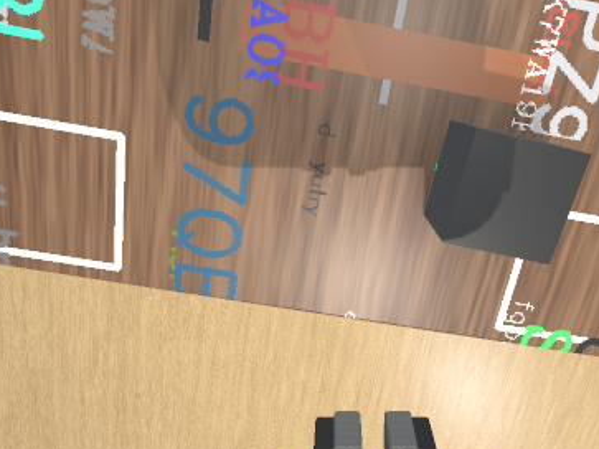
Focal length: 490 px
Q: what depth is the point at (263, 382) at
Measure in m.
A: 1.126
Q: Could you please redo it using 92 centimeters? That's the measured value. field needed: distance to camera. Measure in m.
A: 0.92
